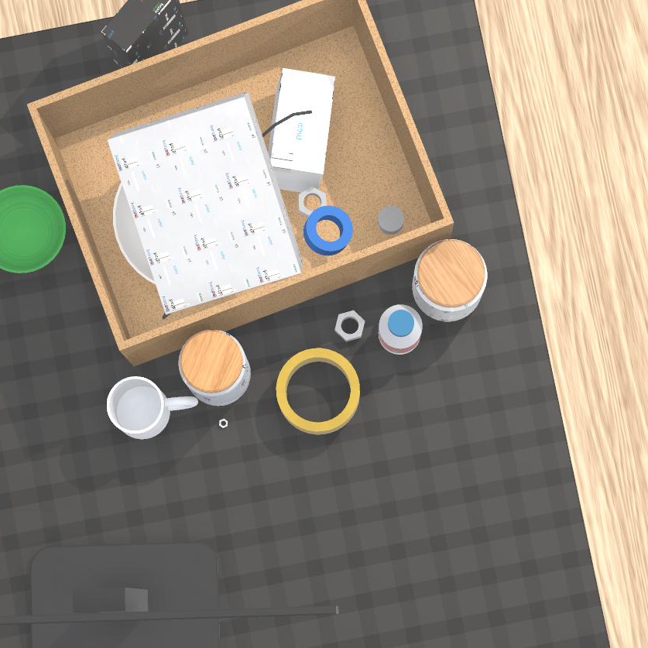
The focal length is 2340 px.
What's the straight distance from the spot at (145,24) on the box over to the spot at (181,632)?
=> 0.7 m
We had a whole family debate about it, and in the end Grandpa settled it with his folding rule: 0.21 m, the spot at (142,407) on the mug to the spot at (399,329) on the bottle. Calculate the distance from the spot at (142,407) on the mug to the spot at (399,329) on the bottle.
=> 0.21 m
